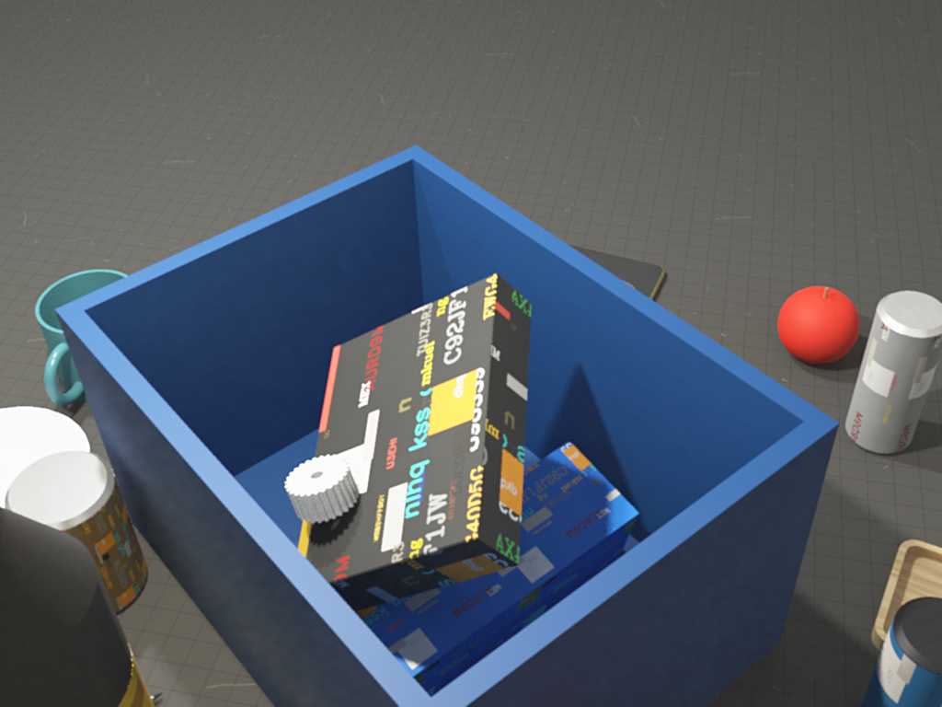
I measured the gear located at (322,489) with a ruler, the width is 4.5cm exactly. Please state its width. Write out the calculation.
Physical size ~ 4.5 cm (your figure)
Answer: 4.5 cm
